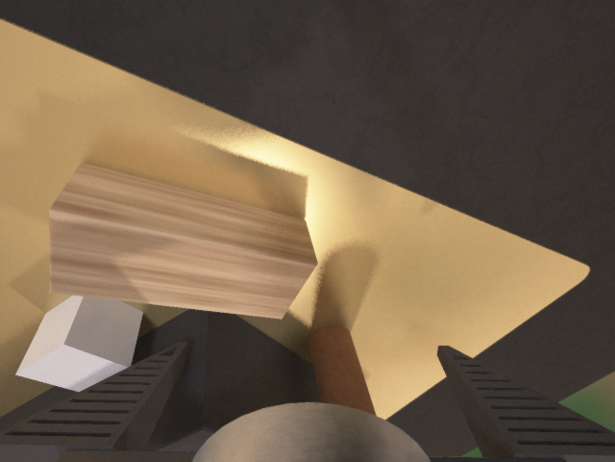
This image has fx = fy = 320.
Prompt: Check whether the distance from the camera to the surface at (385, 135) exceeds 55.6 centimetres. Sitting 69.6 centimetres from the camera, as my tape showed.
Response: Yes

